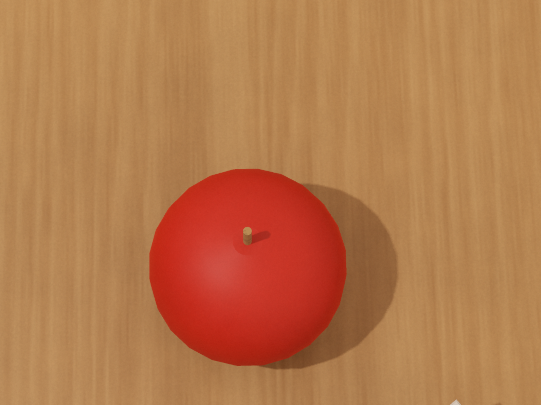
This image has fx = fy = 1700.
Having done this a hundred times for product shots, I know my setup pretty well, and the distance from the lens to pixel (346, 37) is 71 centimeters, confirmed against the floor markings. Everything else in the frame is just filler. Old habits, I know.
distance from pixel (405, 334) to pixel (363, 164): 7.3 centimeters
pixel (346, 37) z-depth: 71 centimeters
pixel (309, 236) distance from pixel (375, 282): 6.9 centimeters
